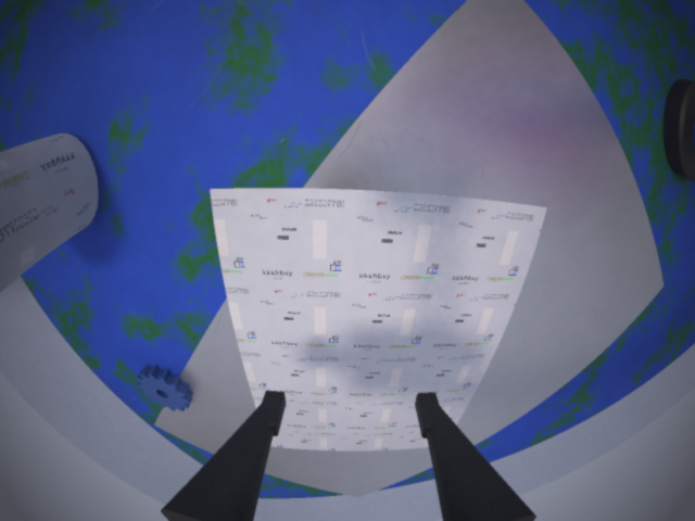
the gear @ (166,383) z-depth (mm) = 228
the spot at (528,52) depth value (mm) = 120
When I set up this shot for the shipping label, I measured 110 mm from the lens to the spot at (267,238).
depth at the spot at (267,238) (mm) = 110
